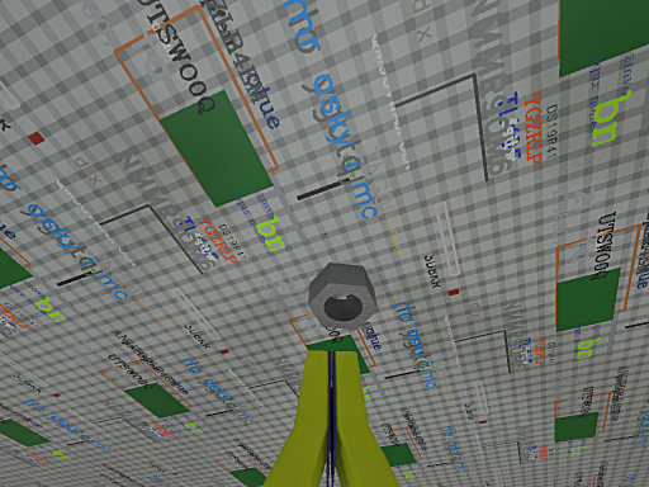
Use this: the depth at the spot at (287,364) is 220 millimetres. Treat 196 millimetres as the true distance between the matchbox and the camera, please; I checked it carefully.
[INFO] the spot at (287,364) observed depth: 220 millimetres
